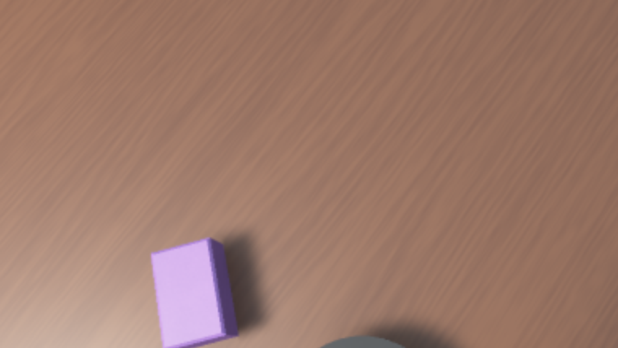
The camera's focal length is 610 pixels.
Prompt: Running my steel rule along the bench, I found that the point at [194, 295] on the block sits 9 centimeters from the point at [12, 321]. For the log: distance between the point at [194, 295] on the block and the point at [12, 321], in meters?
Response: Based on your figure, 0.09 m.

